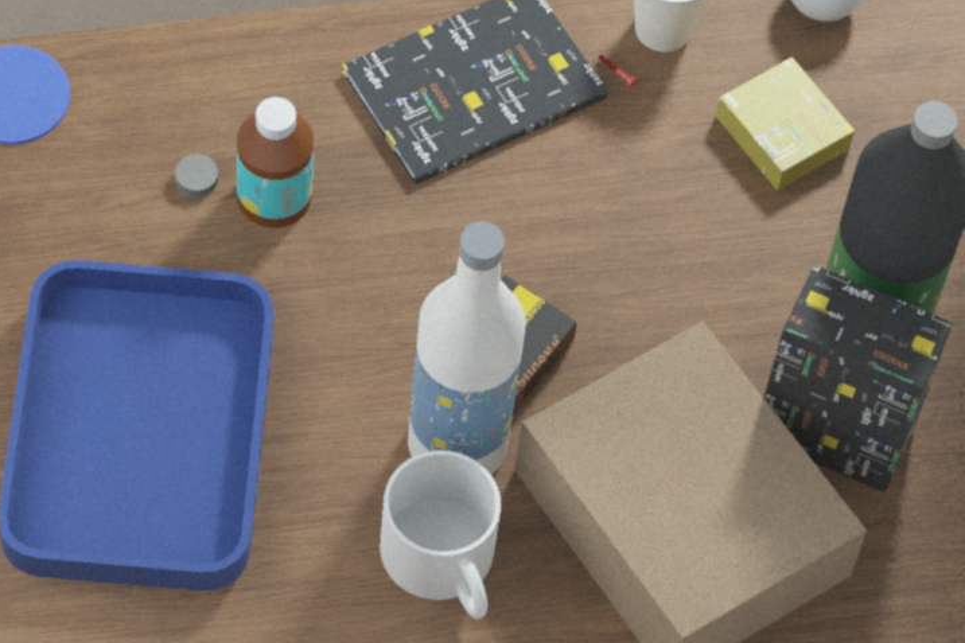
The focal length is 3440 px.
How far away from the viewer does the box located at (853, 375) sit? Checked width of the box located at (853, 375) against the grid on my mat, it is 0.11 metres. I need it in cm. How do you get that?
Actual size ≈ 11.0 cm (your figure)
Opposite edges: (777, 348), (921, 408)
Size in pixels = √((921 − 777)² + (408 − 348)²) = 156 px
Distance from the camera = focal length × actual size ÷ size in pixels = 3440 × 11.0 ÷ 156 = 242.6 cm
